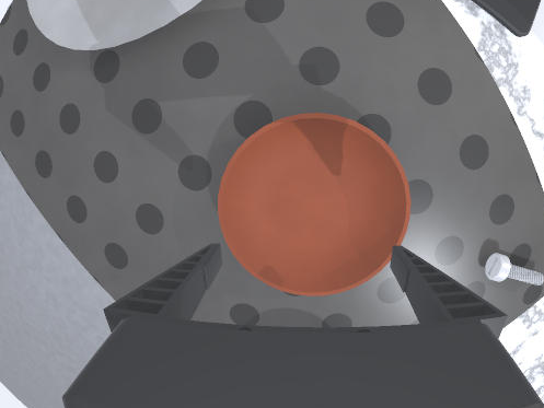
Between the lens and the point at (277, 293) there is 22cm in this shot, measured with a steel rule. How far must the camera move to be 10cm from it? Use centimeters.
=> 12cm.
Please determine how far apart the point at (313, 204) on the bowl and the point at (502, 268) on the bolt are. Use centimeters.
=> 14.9cm.
